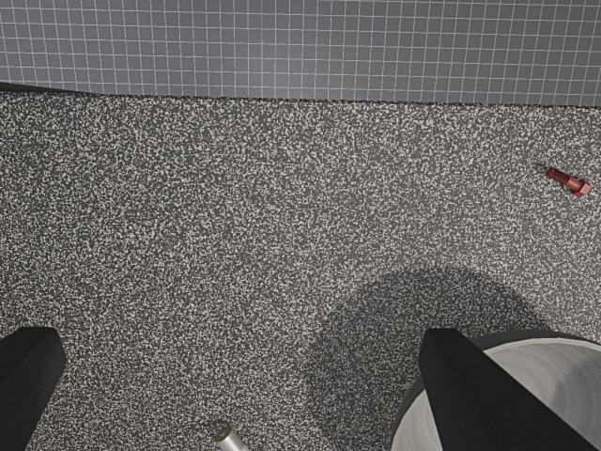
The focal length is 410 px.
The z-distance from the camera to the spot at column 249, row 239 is 0.264 m.
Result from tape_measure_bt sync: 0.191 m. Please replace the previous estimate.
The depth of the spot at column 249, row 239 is 0.191 m.
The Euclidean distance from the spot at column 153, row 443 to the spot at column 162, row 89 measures 0.564 m.
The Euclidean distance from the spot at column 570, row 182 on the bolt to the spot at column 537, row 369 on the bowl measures 0.094 m.
